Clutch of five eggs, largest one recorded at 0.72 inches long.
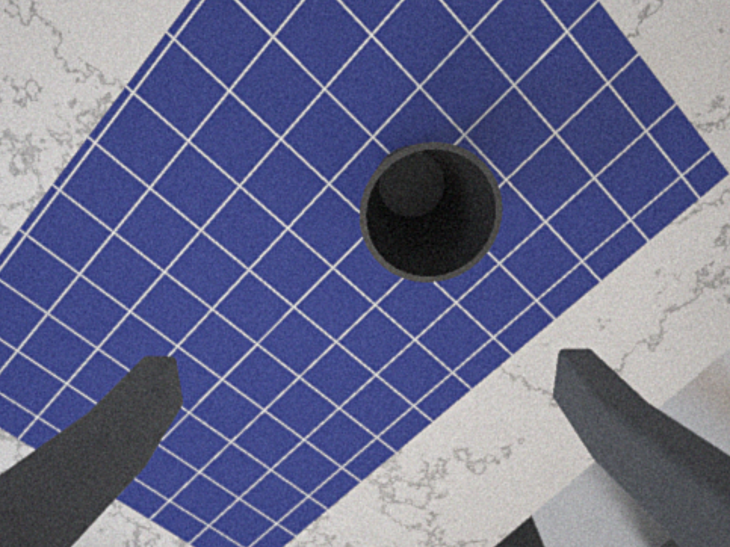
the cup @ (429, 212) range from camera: 11.8 inches
